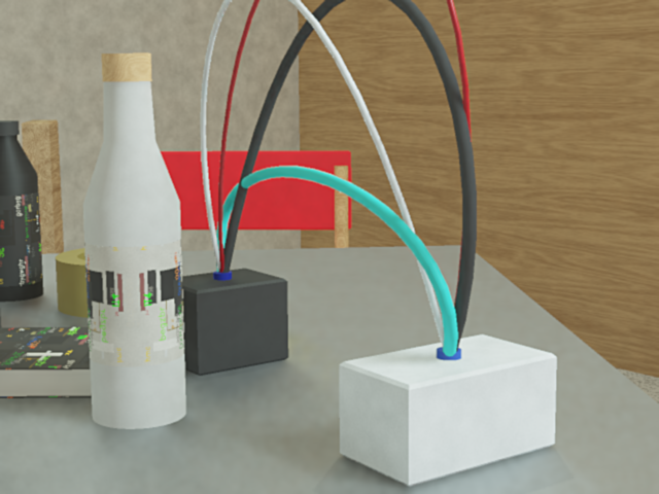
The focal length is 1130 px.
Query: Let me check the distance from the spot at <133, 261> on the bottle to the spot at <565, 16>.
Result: The distance is about 3357 millimeters.
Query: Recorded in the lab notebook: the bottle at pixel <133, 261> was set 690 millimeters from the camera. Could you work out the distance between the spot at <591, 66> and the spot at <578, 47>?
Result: I get 83 millimeters.
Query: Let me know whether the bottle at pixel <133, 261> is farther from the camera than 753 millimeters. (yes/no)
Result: no
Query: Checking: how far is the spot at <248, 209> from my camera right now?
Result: It's 2347 millimeters away.
